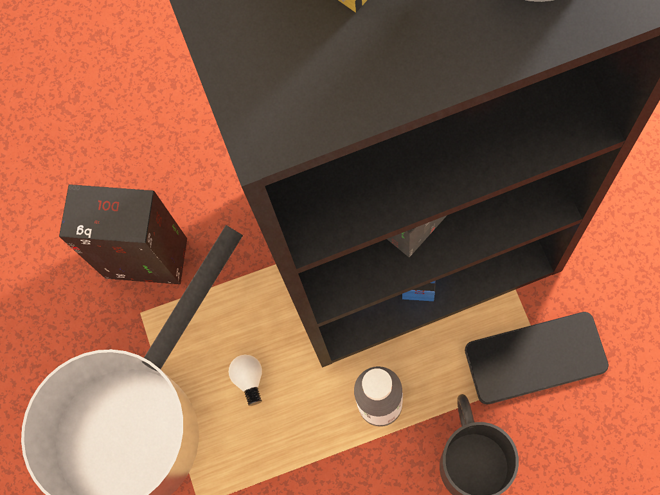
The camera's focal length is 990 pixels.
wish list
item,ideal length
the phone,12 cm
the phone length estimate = 15 cm
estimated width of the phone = 7 cm
